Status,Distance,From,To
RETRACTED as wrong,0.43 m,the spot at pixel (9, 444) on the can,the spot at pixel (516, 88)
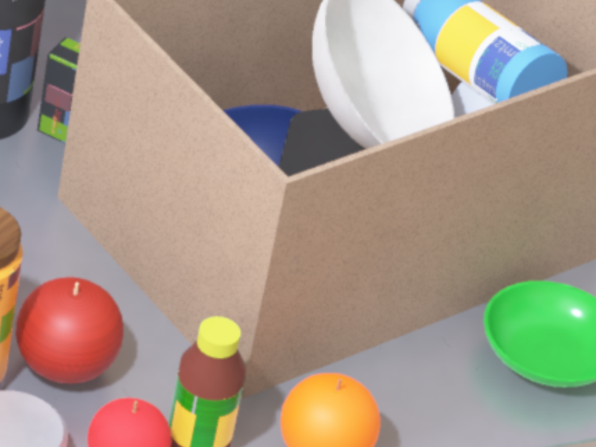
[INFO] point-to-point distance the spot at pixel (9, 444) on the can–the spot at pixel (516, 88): 0.5 m
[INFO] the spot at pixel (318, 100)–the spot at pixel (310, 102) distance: 0.01 m
